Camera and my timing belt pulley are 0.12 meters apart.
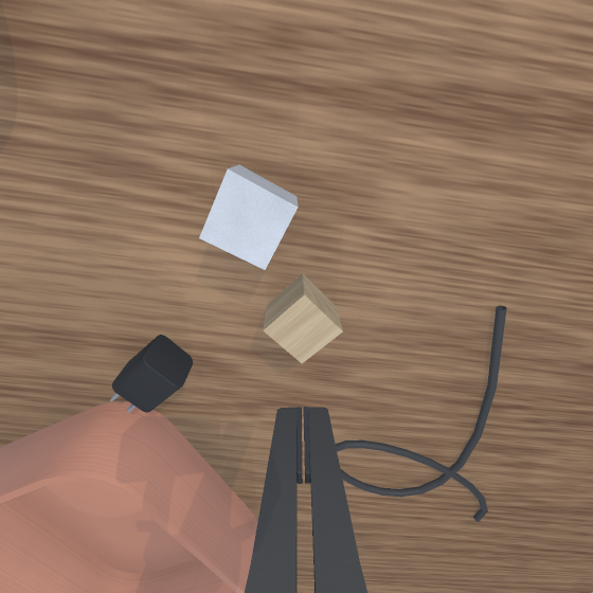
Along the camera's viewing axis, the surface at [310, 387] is 0.23 meters out.
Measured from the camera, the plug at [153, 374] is 0.19 meters away.
